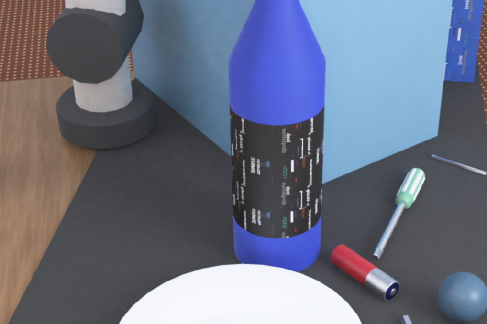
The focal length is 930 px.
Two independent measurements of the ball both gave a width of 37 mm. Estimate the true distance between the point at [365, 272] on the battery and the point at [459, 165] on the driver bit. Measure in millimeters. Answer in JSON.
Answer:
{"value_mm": 197}
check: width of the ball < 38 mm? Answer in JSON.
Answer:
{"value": true}
